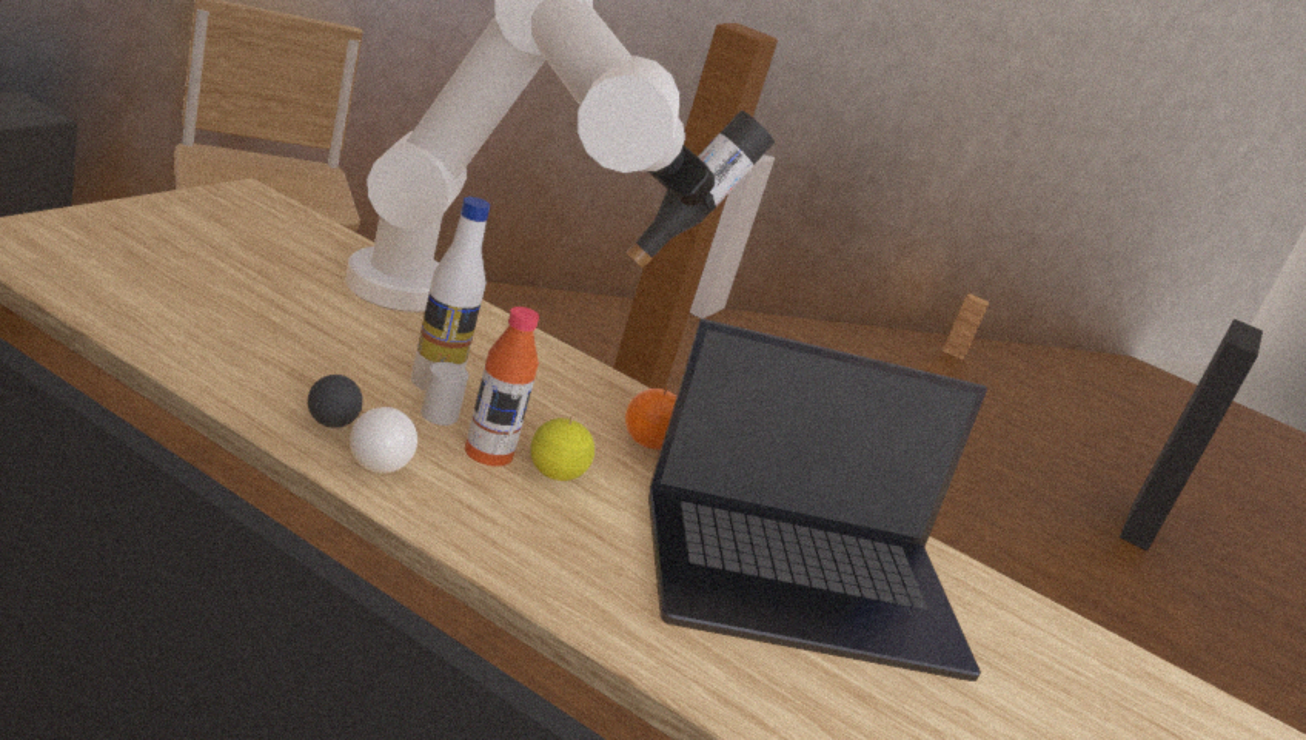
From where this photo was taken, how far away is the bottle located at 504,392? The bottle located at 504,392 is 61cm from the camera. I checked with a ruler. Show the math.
Depth = 61.0 cm (from the question)
There's nothing to calculate: the depth is 61.0 cm.
